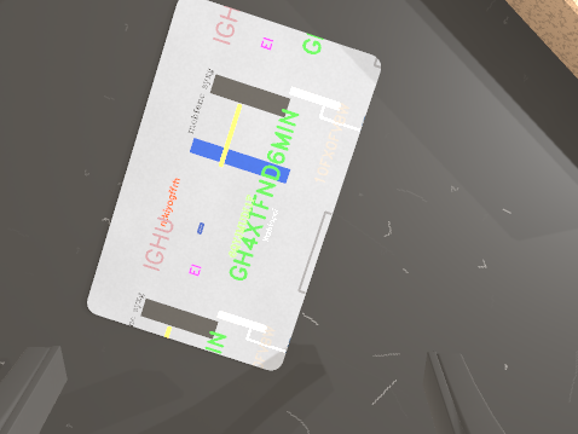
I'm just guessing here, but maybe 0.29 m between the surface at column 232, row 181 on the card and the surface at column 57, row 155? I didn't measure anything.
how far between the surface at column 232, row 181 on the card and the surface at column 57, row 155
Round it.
0.05 m.

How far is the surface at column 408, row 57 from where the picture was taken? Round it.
0.14 m.

